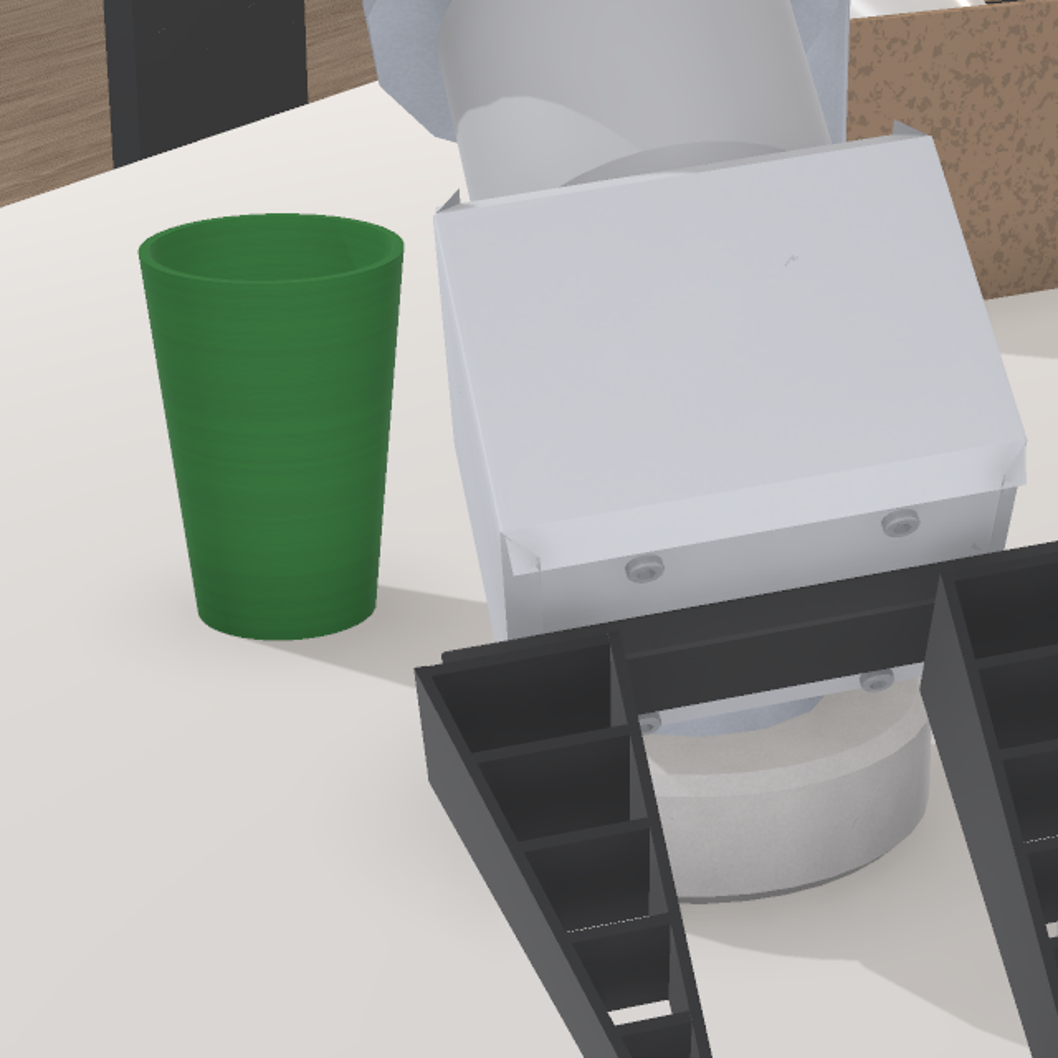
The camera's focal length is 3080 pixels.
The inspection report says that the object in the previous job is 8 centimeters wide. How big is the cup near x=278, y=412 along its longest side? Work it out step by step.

Depth ~ 91.7 cm
Endpoints: (241, 636), (273, 214)
Span in the image = sqrt((273 - 241)**2 + (636 - 214)**2) = 423 px
Actual span = depth * span in the image / focal length = 91.7 * 423 / 3080 = 12.6 cm
